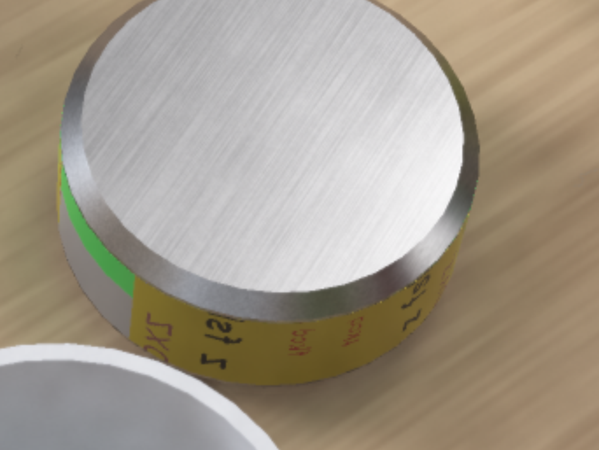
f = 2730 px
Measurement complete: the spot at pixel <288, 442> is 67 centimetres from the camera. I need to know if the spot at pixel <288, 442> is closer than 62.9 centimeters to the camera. No
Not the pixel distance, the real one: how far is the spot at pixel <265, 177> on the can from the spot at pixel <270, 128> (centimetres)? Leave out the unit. 1.4
